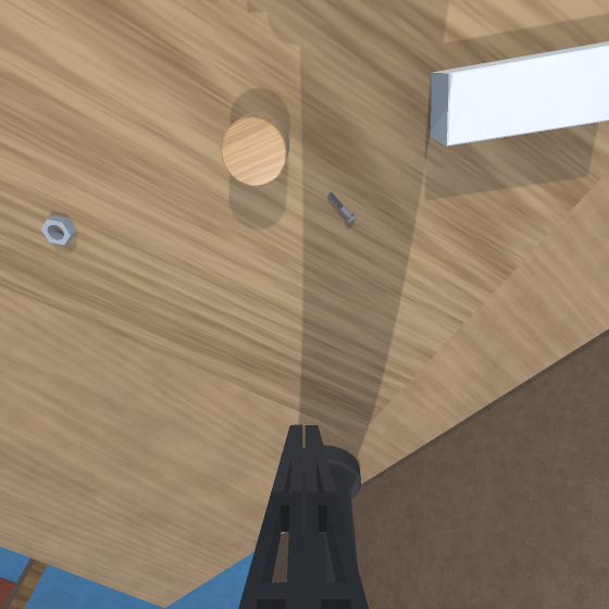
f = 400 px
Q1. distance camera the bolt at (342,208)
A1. The depth is 29.8 centimeters.

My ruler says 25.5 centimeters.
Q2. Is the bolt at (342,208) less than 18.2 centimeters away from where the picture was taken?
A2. No

